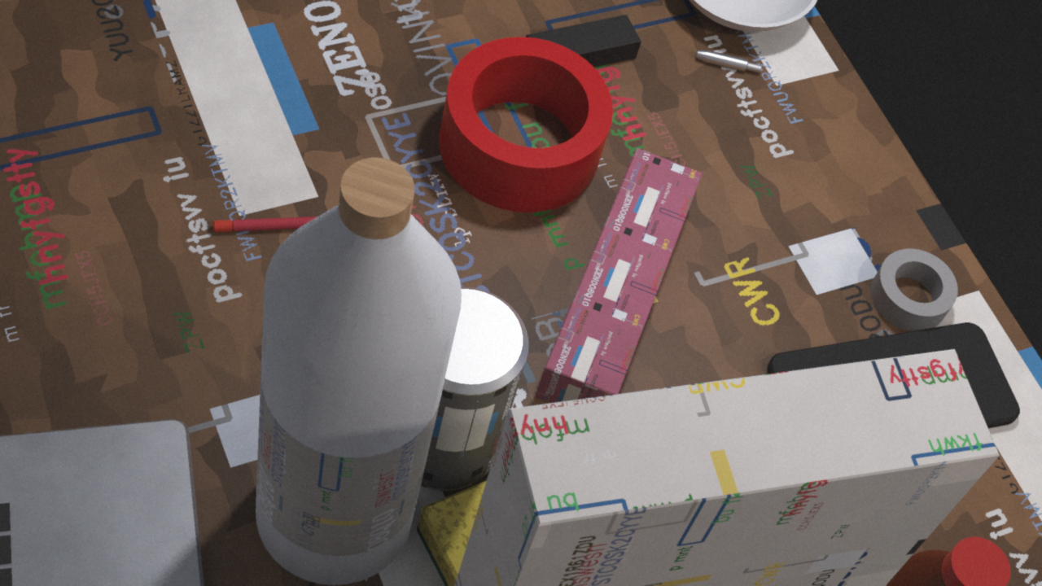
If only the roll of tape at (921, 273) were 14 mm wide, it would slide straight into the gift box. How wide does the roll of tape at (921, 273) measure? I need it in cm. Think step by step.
Distance from the camera ≈ 103.9 cm
Edge pixels: (880, 268), (947, 312)
Size in pixels = √((947 - 880)² + (312 - 268)²) = 80 px
Focal length ≈ 1620 px
Physical size = distance from the camera · size in pixels / focal length = 103.9 · 80 / 1620 = 5.1 cm
